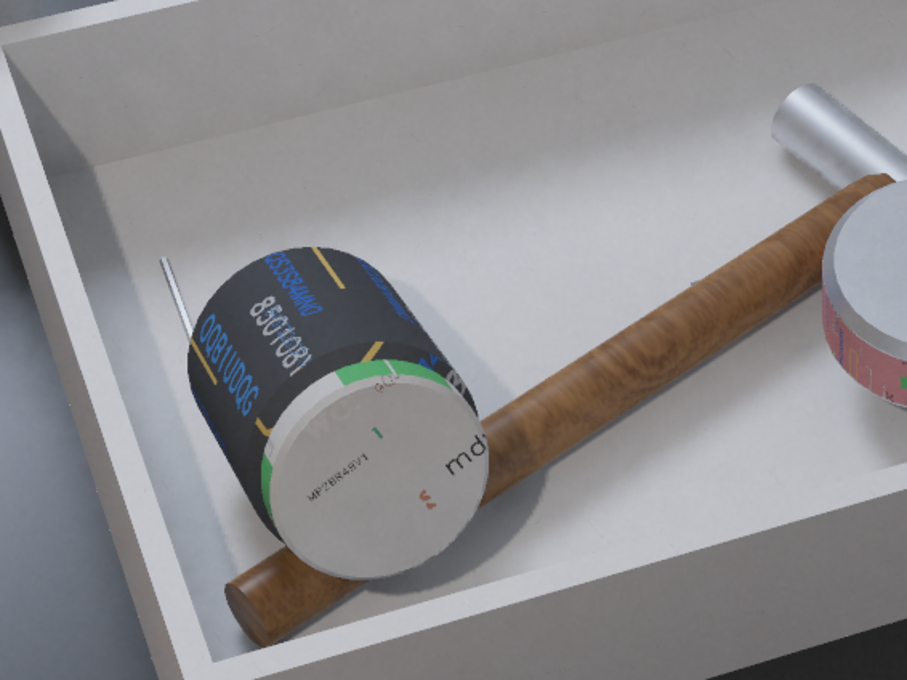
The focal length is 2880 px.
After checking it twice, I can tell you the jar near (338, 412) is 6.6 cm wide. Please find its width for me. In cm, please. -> 6.6 cm
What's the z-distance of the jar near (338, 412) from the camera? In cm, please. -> 78 cm
